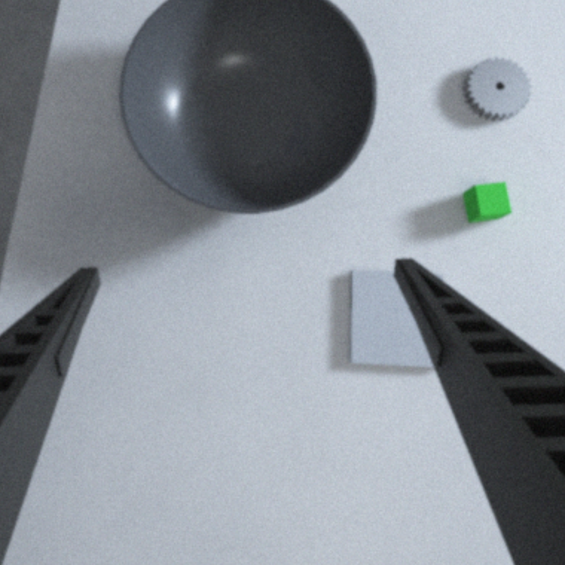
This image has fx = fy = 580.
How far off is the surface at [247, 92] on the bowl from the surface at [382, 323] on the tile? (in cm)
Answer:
21.7
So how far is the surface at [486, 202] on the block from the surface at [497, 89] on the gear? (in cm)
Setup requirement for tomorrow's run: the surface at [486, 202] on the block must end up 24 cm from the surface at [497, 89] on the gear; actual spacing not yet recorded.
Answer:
10.2
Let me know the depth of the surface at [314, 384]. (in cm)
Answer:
45.2
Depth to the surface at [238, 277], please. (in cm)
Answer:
45.7
